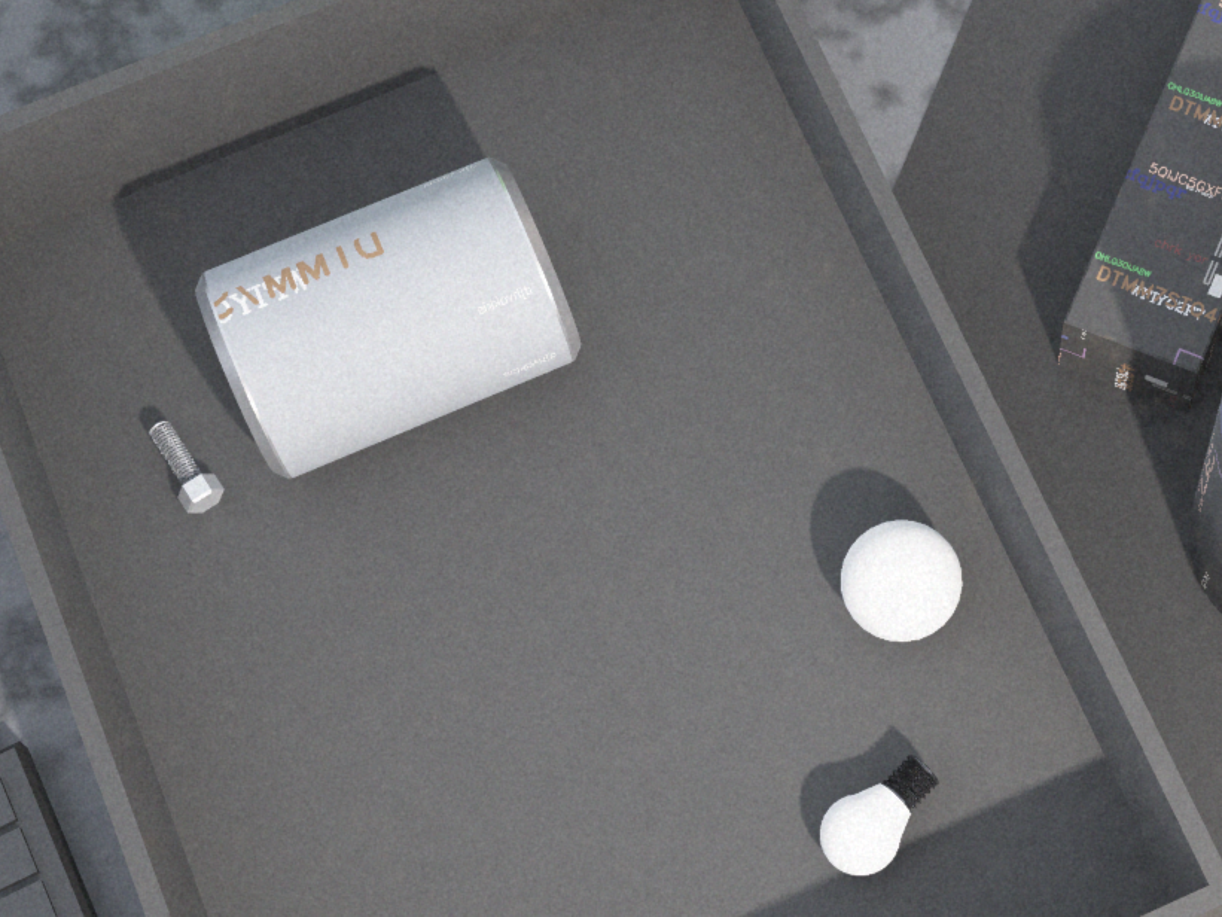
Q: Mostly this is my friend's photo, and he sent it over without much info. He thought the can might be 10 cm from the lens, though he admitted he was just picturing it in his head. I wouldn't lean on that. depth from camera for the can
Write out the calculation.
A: Actual span ≈ 7.3 cm
Opposite edges: (345, 215), (430, 420)
Span in the image = √((430 - 345)² + (420 - 215)²) = 222 px
Focal length ≈ 2960 px
Depth = focal length · actual span / span in the image = 2960 · 7.3 / 222 = 97.3 cm
